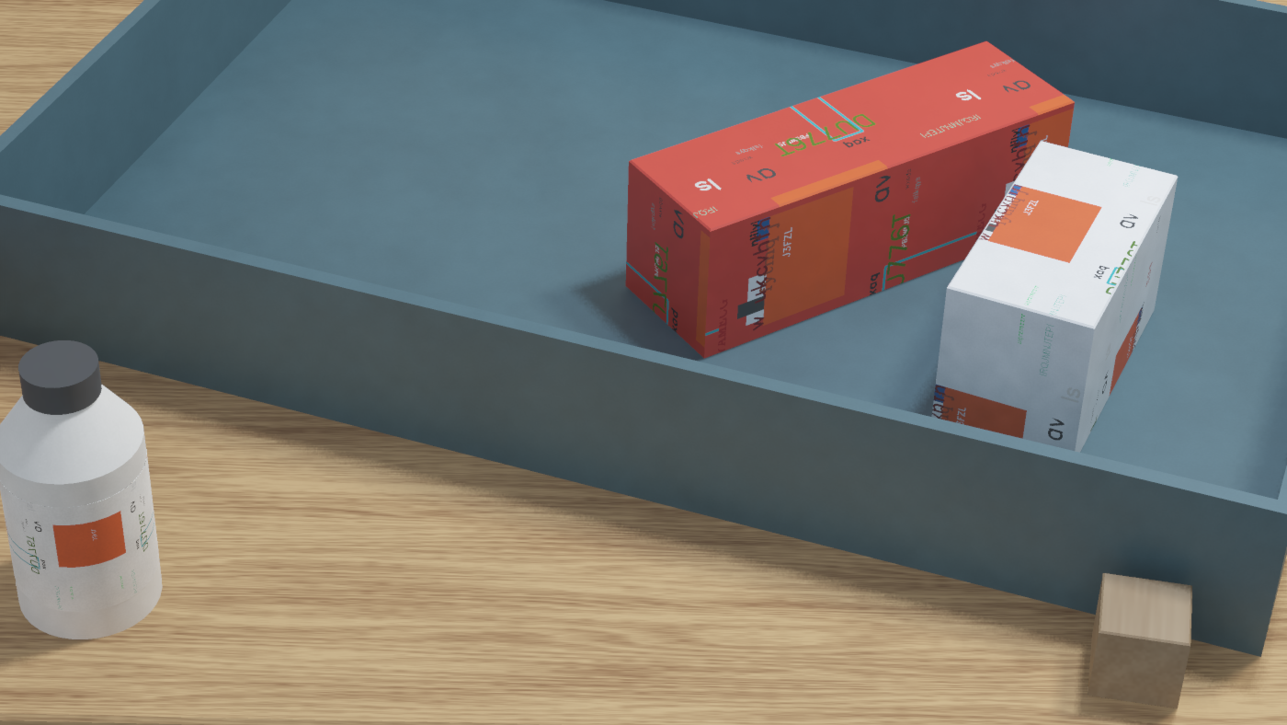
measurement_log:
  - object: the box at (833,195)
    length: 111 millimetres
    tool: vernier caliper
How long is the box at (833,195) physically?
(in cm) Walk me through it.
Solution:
True size ≈ 11.1 cm (your figure)
There's nothing to calculate: the length is 11.1 cm.
